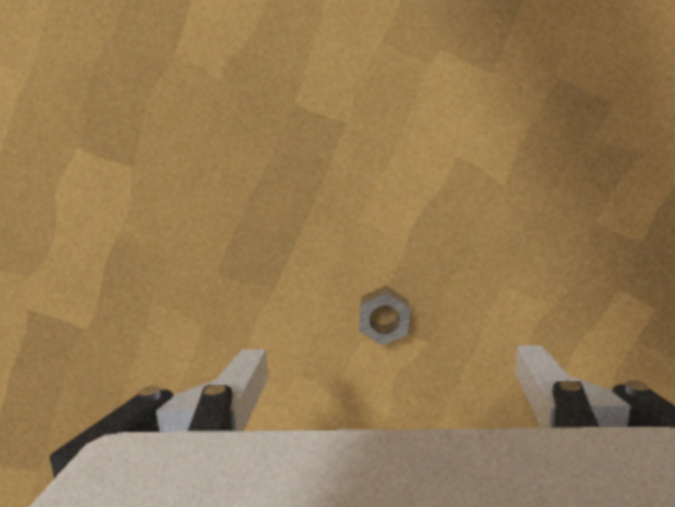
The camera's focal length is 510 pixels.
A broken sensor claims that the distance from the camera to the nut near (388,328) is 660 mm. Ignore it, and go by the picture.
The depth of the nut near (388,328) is 204 mm.
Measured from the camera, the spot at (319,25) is 183 mm away.
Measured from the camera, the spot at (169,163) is 198 mm away.
